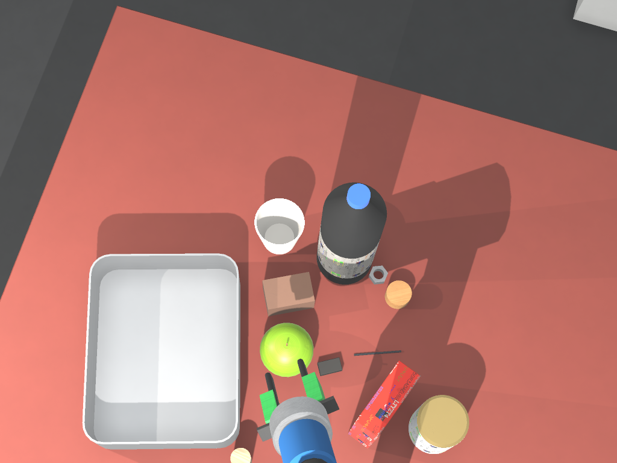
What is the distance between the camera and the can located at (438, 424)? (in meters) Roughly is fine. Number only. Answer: 1.5
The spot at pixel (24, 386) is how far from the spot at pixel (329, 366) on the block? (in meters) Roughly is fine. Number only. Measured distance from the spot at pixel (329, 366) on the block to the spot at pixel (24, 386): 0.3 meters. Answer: 0.3
